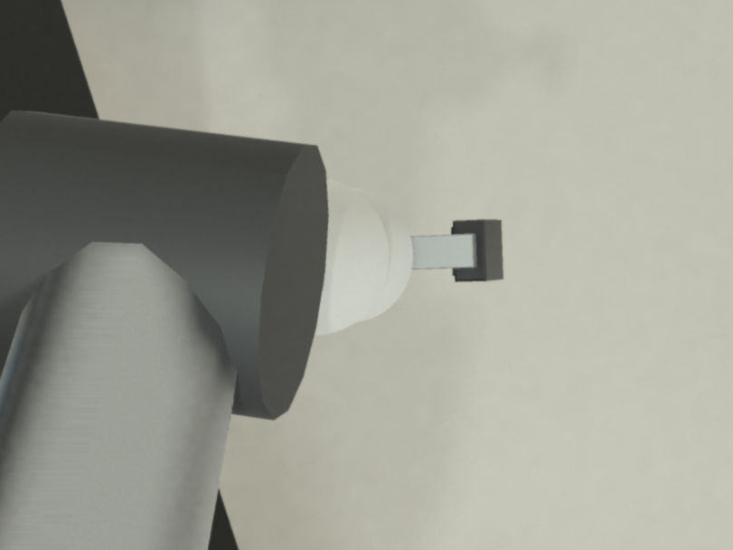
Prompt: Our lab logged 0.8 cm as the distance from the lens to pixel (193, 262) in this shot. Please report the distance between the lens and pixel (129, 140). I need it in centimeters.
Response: 51.9 cm

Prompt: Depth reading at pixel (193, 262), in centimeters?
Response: 0.8 cm can't be right. It looks like about 49.3 cm.

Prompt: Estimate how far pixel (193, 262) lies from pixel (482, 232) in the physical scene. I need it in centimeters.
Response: 23.4 cm

